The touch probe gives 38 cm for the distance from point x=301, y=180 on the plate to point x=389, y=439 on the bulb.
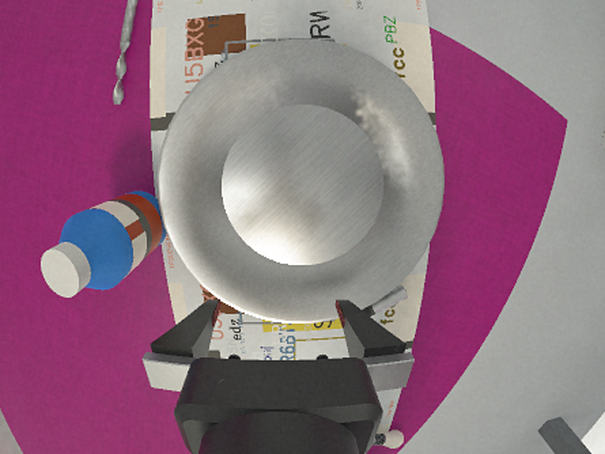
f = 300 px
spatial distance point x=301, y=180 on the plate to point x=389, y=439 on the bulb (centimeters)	38
